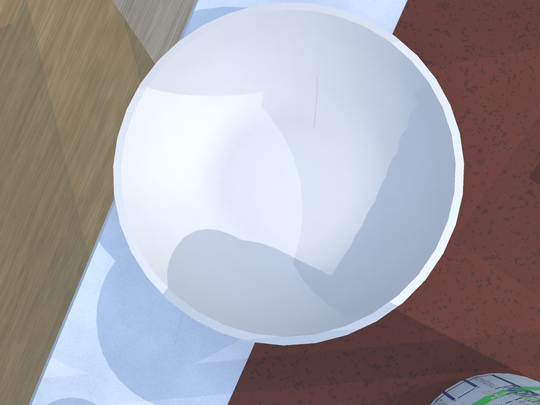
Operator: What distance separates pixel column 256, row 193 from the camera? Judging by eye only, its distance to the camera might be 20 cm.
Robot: About 23.3 cm.
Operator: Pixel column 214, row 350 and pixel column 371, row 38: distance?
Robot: About 14.1 cm.
